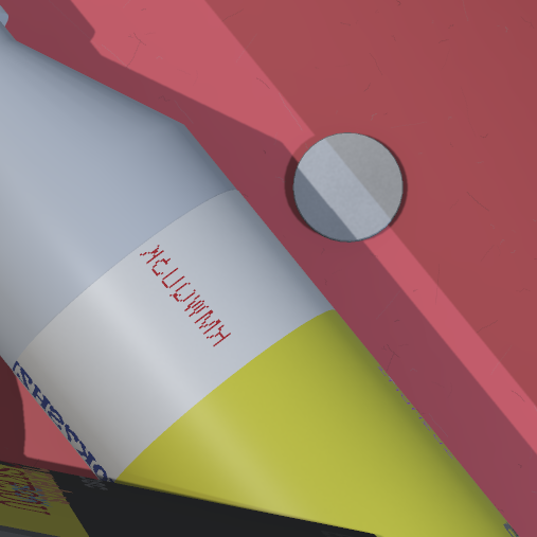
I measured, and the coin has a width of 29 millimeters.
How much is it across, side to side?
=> 29 millimeters
